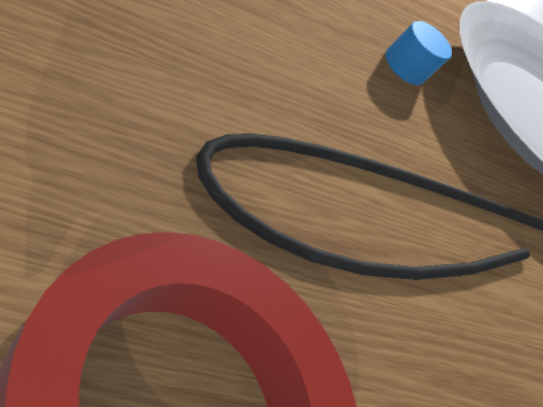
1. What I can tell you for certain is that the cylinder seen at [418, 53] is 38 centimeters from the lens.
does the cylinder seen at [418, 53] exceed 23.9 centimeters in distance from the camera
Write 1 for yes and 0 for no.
1
